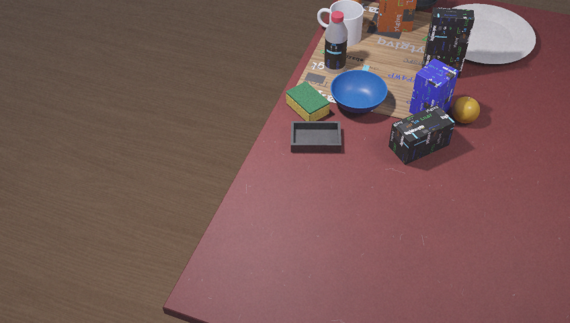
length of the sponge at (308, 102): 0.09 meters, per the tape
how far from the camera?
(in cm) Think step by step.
Actual size = 9.0 cm (from the question)
Endpoints: (292, 88), (323, 116)
Apparent size = √((323 − 292)² + (116 − 88)²) = 42 px
Focal length ≈ 610 px
Depth = focal length × actual size ÷ apparent size = 610 × 9.0 ÷ 42 = 130.7 cm
